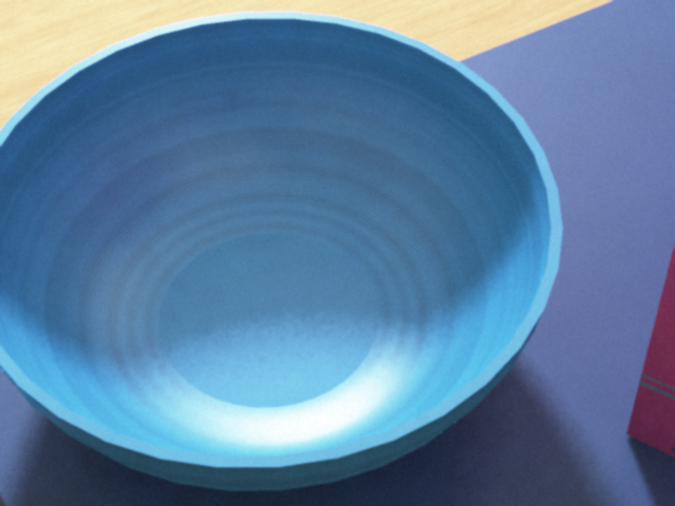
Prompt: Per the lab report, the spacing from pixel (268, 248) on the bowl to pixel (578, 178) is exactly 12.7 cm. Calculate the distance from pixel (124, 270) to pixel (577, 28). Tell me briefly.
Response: Straight line: 22.9 cm.

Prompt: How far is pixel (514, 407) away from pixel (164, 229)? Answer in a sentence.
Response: I get 14.8 cm.

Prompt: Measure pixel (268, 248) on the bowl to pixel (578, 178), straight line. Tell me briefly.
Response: 12.7 cm, going by the figure you gave.

